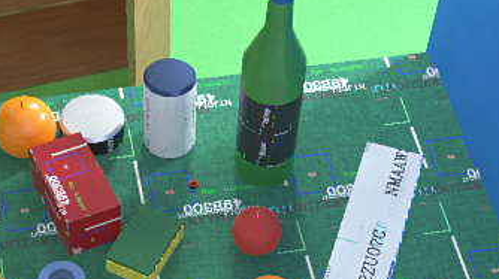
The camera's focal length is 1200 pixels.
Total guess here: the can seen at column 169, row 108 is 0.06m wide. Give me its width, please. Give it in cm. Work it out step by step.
Depth ≈ 149.9 cm
Edges: (144, 108), (194, 108)
Apparent span = 194 − 144 = 50 px
True span = depth × apparent span ÷ focal length = 149.9 × 50 ÷ 1200 = 6.2 cm
